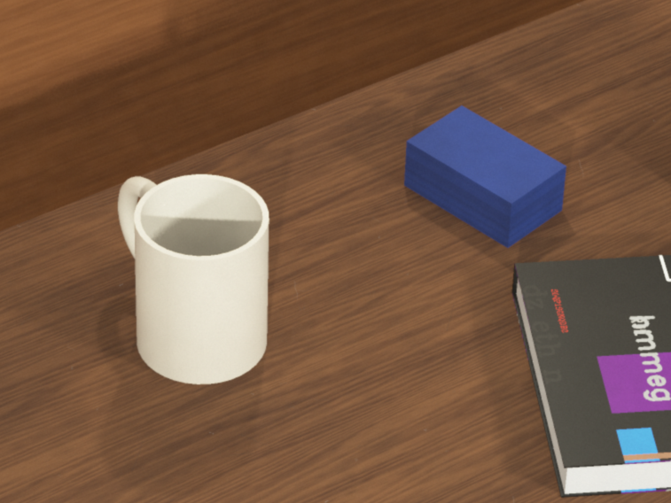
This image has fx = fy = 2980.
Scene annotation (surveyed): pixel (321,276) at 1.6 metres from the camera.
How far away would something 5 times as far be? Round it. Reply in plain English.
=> That comes to 8 metres.
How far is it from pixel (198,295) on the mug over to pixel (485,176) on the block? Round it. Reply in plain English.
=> 0.2 metres
